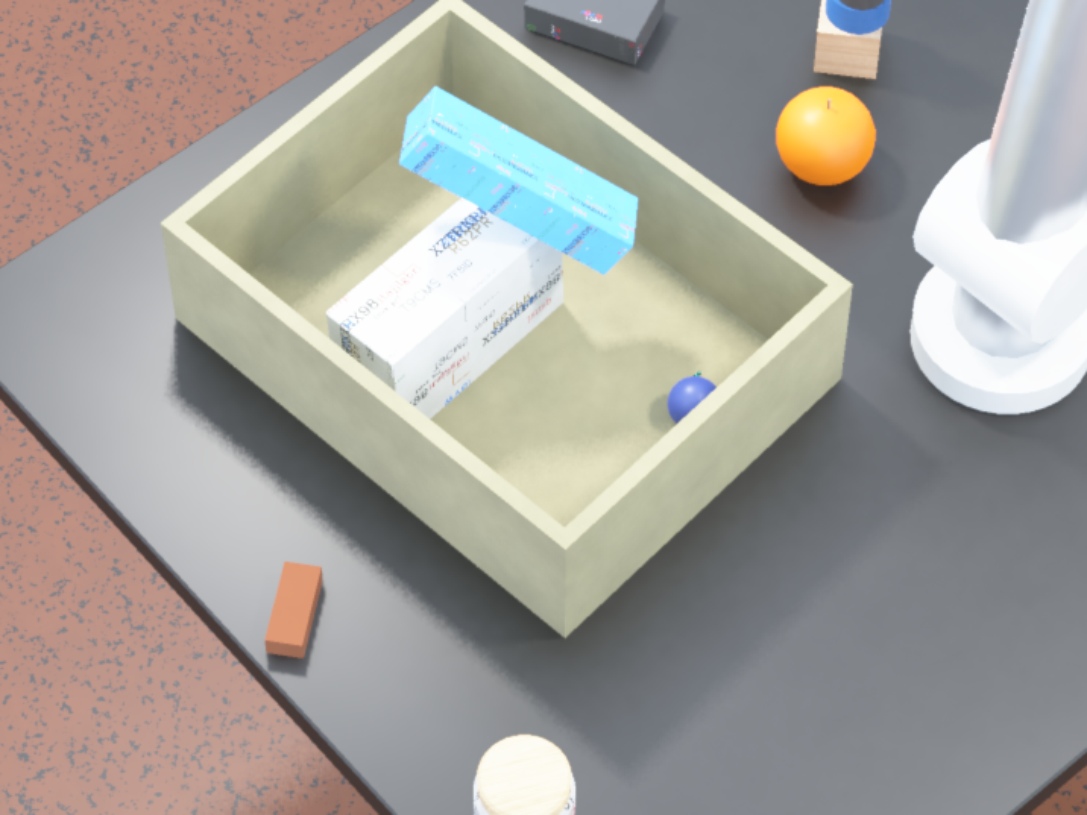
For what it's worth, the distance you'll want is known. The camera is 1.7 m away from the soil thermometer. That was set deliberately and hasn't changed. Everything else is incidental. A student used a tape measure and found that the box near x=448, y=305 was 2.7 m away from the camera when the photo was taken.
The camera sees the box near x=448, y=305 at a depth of 2.7 m.
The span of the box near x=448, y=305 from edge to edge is 0.2 m.
